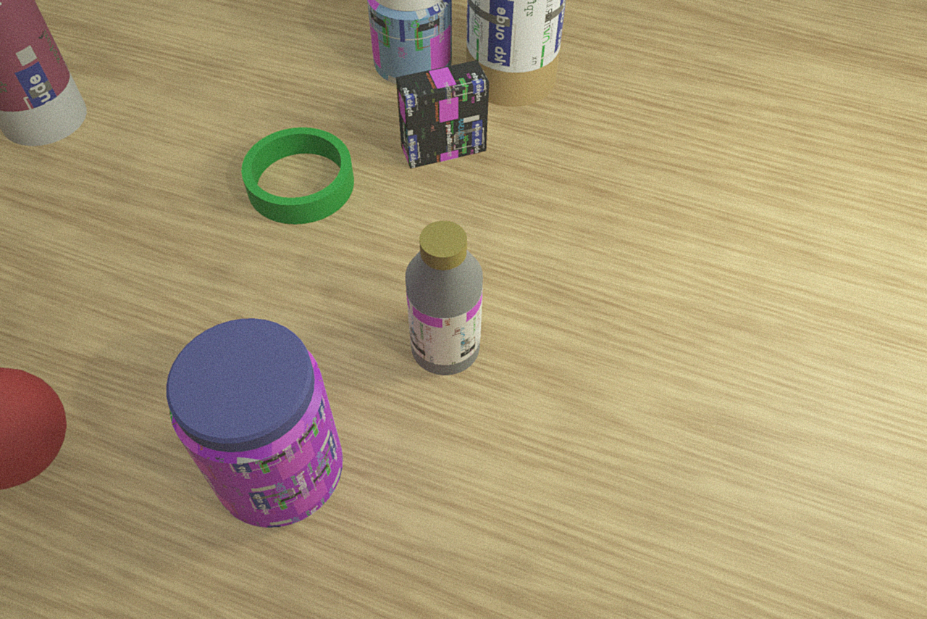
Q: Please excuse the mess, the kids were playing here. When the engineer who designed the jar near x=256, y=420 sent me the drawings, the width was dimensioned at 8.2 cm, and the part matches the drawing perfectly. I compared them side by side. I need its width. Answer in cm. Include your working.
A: Actual size ≈ 8.2 cm (as stated)
No estimate is needed, so the answer is 8.2 cm.
